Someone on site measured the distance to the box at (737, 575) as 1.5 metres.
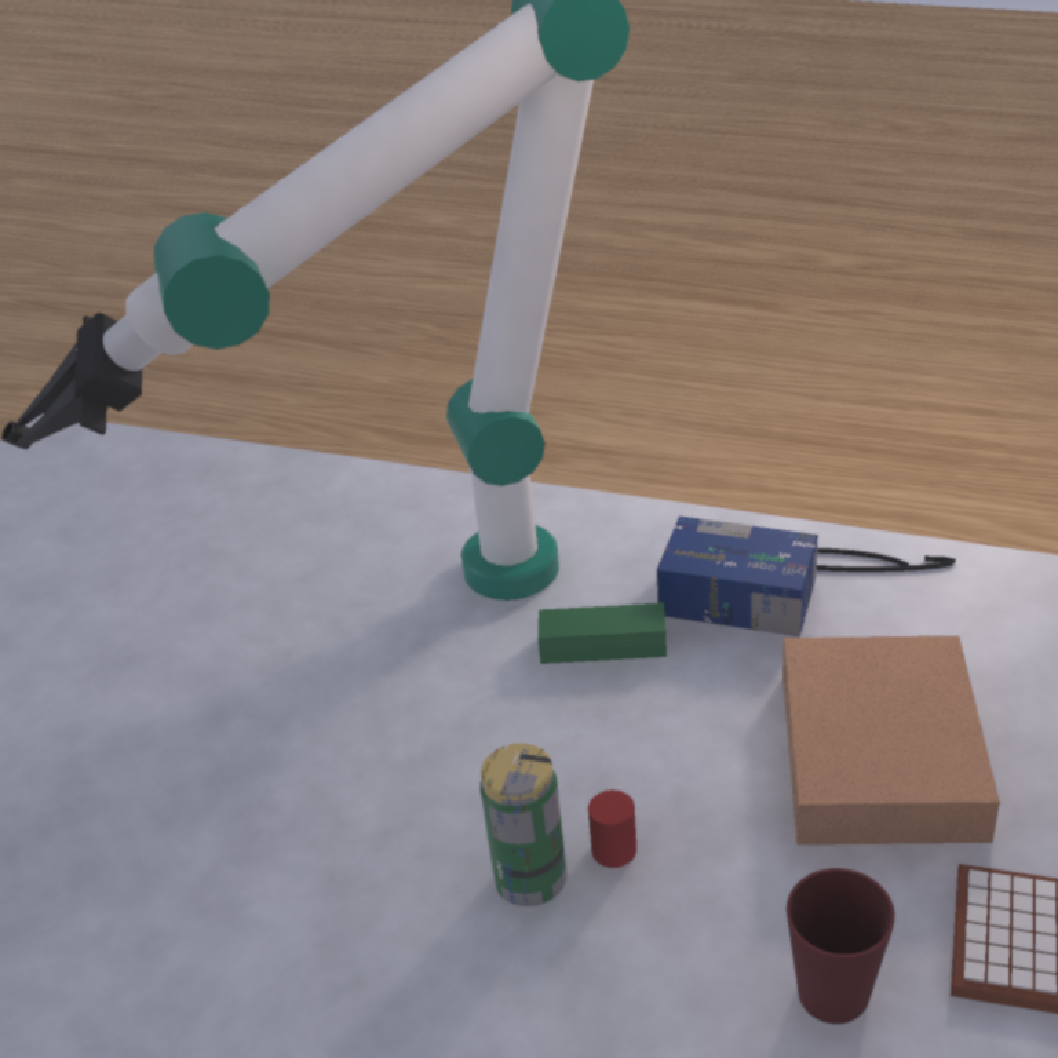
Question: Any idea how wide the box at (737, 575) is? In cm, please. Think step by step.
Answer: Distance from the camera = 150.0 cm (from the question)
Endpoints: (728, 625), (742, 526)
Size in pixels = sqrt((742 - 728)^2 + (625 - 526)^2) = 100 px
Focal length ≈ 1370 px
True size = distance from the camera * size in pixels / focal length = 150.0 * 100 / 1370 = 10.9 cm
